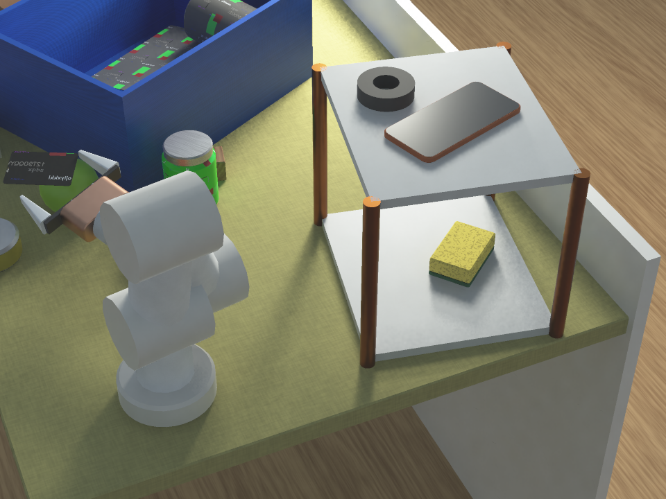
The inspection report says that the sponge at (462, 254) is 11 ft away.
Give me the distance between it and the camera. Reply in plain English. You said it's 11 ft.
